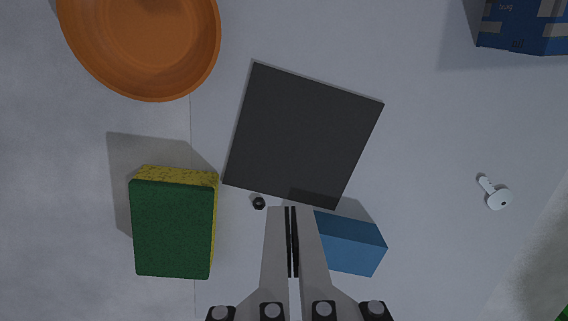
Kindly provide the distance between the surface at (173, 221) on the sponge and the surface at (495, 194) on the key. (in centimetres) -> 27.1 cm
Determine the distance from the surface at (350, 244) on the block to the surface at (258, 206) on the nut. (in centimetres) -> 8.2 cm
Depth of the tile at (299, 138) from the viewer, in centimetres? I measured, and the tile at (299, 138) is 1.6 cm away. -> I think there's been a mix-up: it looks like 22.6 cm, not 1.6 cm.
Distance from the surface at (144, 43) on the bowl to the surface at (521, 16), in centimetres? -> 22.5 cm
